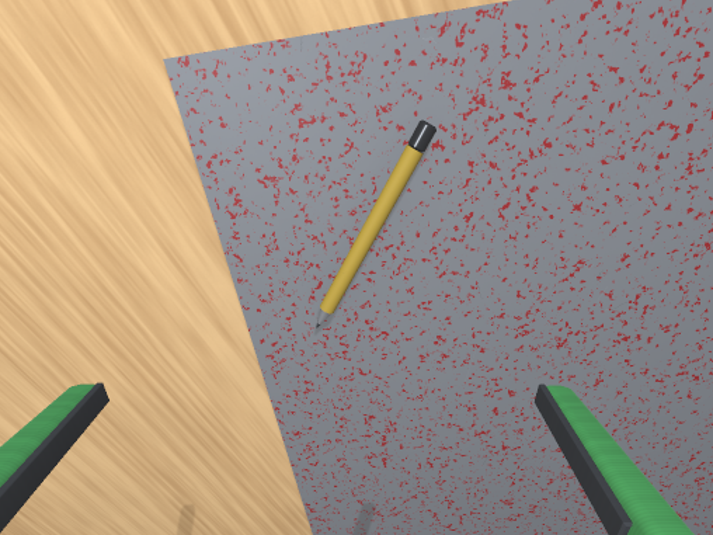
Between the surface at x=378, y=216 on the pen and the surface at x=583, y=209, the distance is 0.097 m.
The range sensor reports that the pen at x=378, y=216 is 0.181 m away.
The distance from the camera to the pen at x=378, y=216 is 0.181 m.
